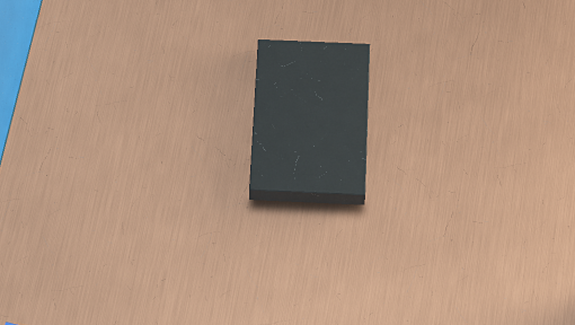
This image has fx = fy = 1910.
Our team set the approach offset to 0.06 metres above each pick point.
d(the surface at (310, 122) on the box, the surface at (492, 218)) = 0.18 metres.
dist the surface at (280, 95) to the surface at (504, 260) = 0.24 metres.
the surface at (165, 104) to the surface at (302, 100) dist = 0.13 metres.
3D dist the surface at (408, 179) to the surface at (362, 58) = 0.12 metres.
